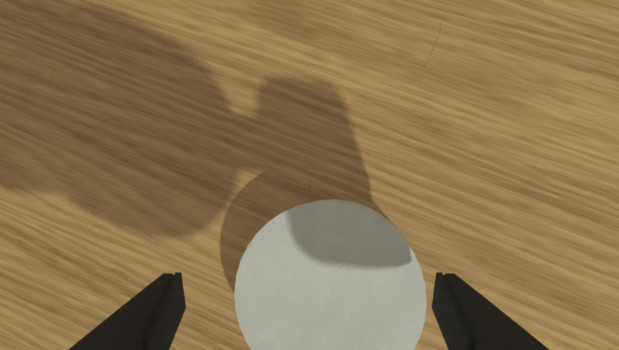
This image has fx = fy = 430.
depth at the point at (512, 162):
145 mm
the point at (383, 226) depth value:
130 mm
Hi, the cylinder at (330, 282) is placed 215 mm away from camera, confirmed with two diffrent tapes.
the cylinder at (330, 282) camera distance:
215 mm
